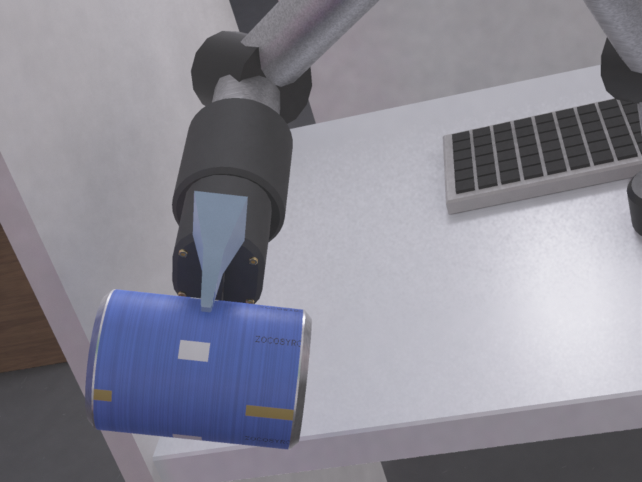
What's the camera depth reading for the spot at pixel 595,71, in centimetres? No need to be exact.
Around 108 centimetres
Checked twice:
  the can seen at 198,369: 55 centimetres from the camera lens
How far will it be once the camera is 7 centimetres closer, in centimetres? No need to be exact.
48 centimetres
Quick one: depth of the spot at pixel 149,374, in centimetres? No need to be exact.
Around 55 centimetres
